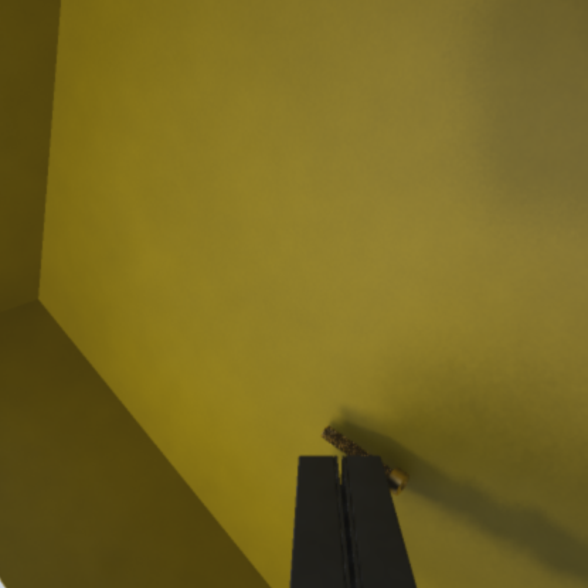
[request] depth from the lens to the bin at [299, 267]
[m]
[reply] around 0.132 m
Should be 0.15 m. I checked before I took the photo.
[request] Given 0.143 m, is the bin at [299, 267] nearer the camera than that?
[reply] nope
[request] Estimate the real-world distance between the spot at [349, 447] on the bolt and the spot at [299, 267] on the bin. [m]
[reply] around 0.055 m
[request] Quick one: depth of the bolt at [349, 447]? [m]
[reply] around 0.155 m
